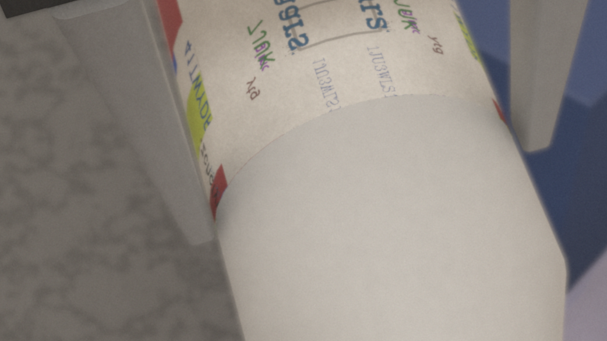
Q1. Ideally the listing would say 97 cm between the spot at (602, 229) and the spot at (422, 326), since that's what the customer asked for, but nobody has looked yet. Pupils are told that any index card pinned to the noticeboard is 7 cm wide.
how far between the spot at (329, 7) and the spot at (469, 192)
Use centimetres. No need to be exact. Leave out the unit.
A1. 6

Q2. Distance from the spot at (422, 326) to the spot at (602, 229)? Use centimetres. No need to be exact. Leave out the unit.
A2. 111

